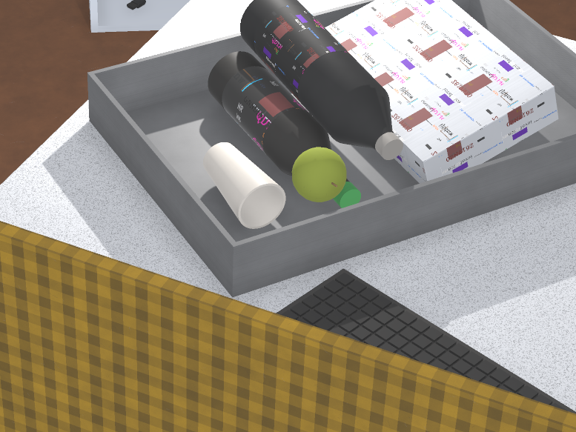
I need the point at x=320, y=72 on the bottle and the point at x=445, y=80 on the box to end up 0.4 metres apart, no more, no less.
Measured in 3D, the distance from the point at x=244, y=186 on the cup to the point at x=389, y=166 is 0.2 metres.
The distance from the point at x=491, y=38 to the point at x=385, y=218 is 0.3 metres.
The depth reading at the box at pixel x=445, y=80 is 2.2 metres.
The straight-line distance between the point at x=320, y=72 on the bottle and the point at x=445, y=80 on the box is 0.2 metres.
